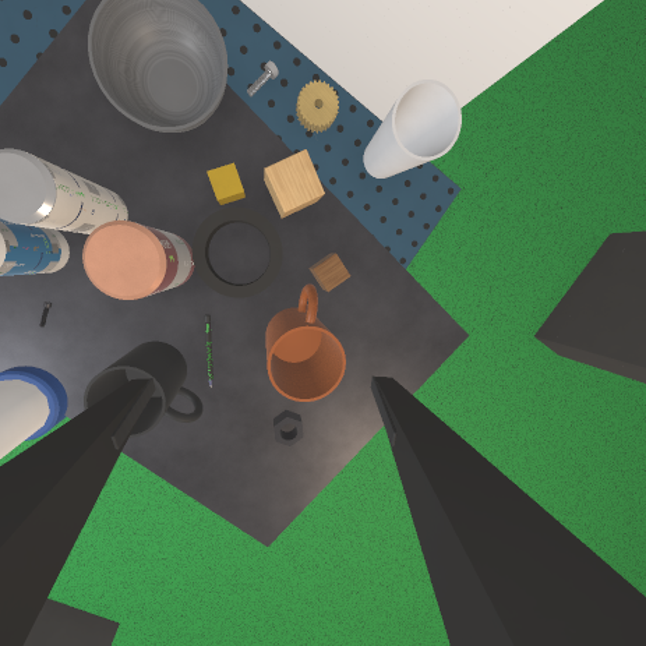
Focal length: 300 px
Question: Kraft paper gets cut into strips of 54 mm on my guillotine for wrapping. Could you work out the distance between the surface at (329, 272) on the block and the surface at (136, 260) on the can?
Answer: 206 mm.

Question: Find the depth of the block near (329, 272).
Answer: 360 mm.

